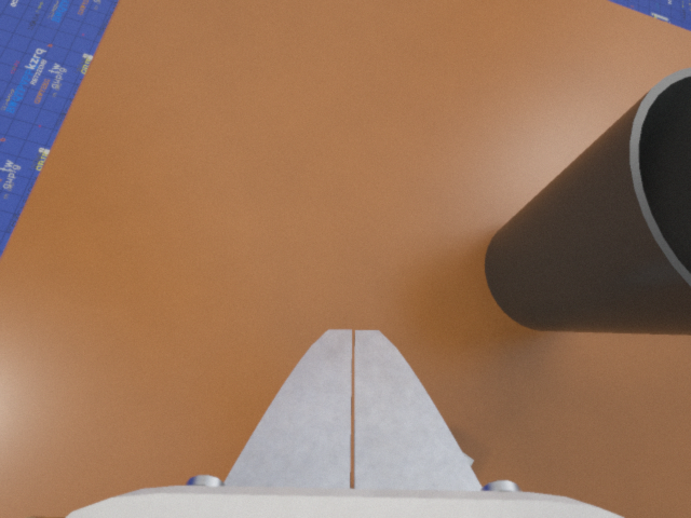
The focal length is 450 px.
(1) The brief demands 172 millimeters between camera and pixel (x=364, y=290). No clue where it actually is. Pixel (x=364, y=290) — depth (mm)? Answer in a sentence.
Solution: I'd estimate 224 millimeters.
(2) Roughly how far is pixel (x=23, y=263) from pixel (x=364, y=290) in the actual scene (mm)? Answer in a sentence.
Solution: I'd say 155 millimeters.
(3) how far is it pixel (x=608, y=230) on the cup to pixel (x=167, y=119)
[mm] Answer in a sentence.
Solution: That's roughly 204 millimeters.
